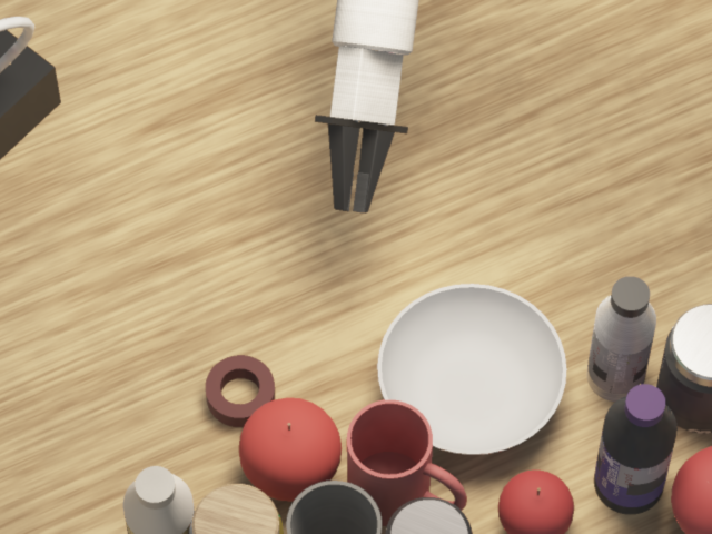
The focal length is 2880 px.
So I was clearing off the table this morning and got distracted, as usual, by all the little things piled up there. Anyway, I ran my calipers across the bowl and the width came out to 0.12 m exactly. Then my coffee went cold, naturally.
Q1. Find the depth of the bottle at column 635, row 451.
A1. 1.8 m

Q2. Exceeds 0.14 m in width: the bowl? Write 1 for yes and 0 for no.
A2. 0

